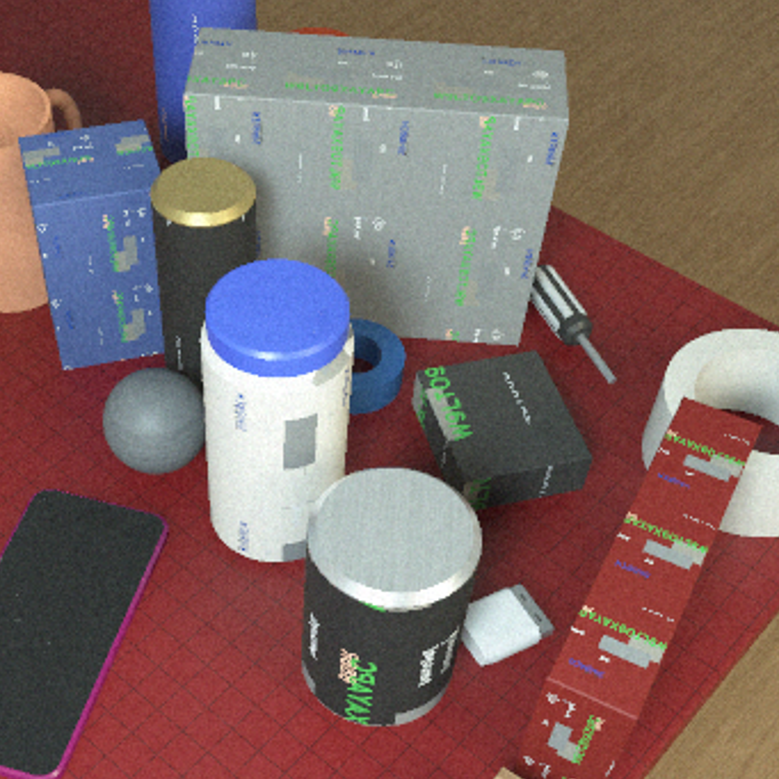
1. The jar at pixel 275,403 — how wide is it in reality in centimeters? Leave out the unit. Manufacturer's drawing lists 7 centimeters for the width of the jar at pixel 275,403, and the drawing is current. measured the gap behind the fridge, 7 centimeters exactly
7
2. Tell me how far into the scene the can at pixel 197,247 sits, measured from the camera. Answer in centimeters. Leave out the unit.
65
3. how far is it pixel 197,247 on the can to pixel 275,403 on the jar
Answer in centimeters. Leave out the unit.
13
